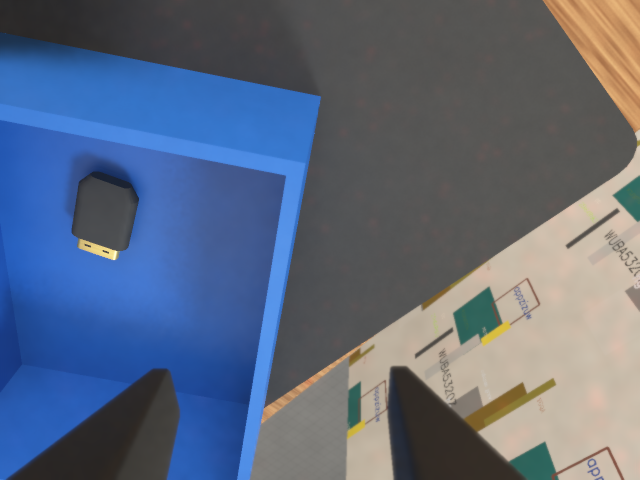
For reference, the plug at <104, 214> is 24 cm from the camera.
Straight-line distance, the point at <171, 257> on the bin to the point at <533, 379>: 43 cm.
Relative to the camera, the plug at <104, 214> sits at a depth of 24 cm.
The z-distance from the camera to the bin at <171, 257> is 26 cm.
